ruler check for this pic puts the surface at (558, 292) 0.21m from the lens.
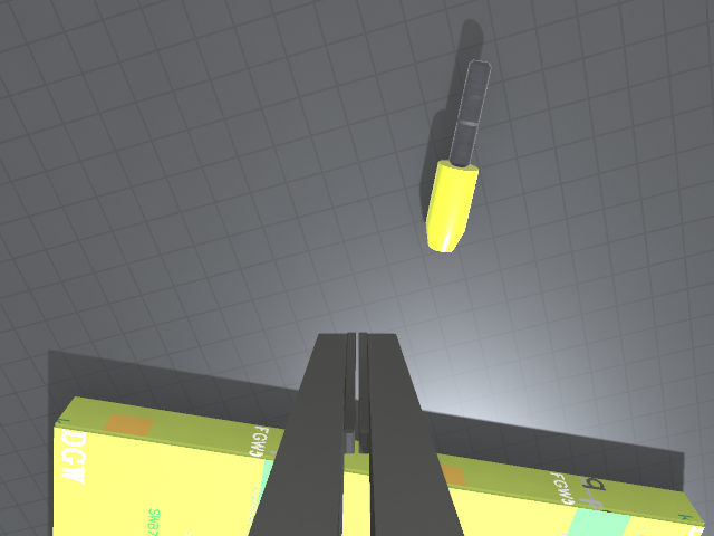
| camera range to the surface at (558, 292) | 0.21m |
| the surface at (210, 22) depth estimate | 0.178m |
